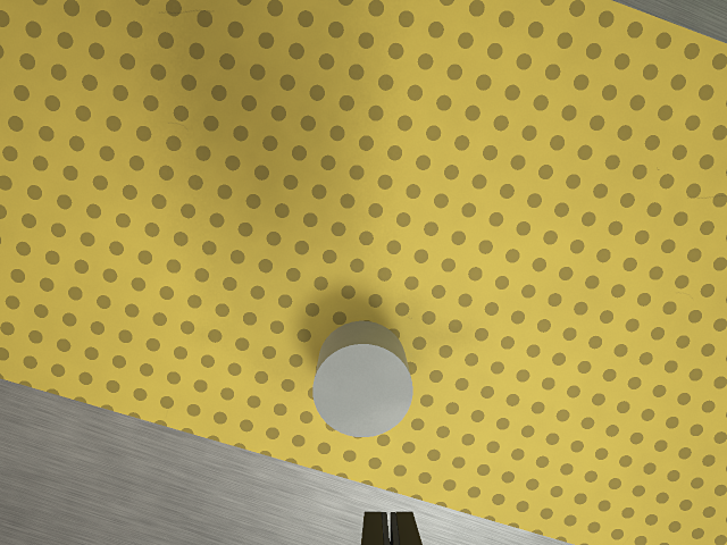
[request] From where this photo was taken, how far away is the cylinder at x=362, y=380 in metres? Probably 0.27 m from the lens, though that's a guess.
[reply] 0.235 m.
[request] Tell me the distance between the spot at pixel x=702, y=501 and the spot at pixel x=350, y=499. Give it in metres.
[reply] 0.196 m.
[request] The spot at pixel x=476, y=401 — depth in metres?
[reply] 0.275 m.
